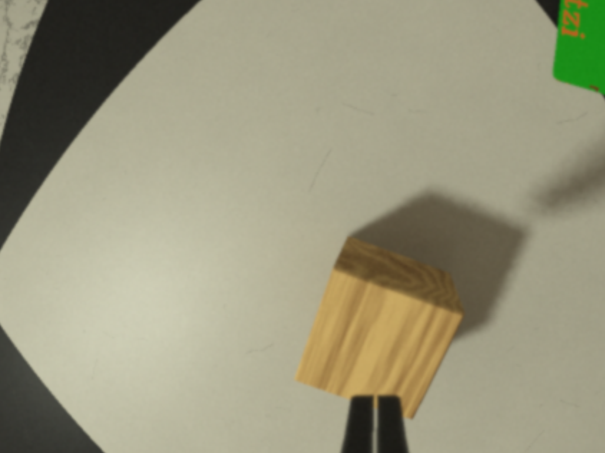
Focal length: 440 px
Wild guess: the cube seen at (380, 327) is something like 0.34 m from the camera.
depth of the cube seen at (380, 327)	0.13 m
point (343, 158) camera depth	0.16 m
